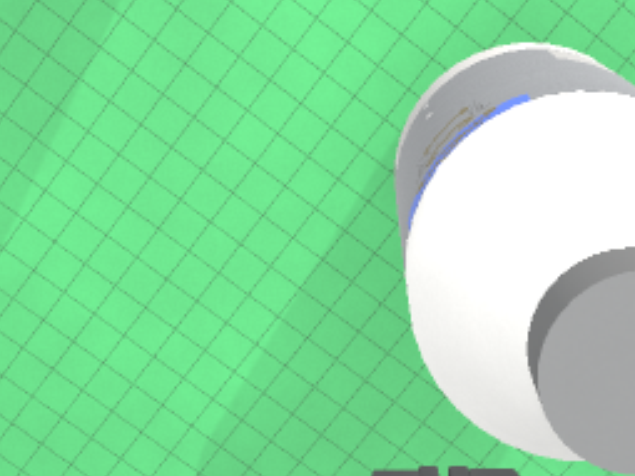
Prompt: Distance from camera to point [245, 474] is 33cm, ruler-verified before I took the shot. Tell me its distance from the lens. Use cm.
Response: 33cm

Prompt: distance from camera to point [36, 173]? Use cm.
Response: 31cm

